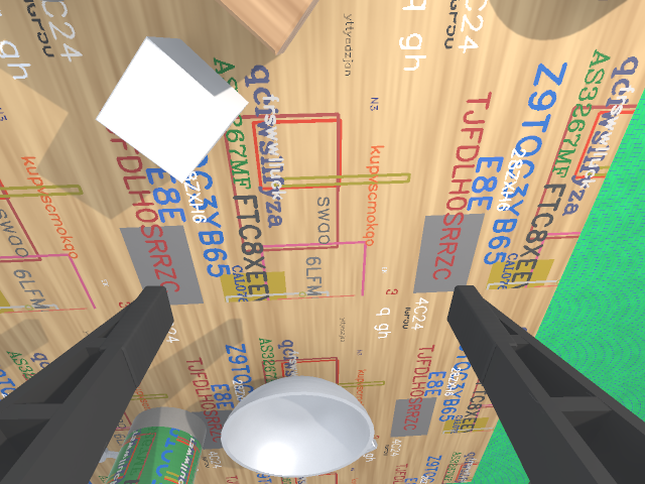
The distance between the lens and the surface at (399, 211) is 176 mm.
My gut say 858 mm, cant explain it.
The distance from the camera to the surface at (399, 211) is 176 mm.
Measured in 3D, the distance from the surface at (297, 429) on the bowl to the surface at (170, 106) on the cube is 251 mm.
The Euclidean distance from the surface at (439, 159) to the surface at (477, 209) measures 38 mm.
